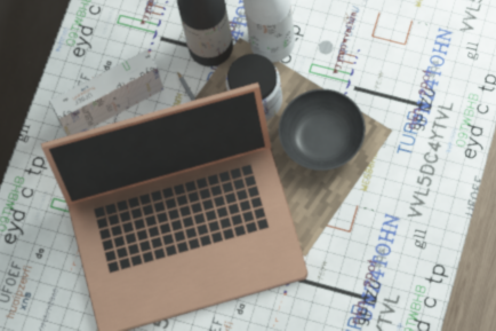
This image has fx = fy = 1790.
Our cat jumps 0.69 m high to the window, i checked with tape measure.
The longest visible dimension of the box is 0.18 m.
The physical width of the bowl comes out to 0.14 m.
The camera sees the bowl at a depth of 2.94 m.
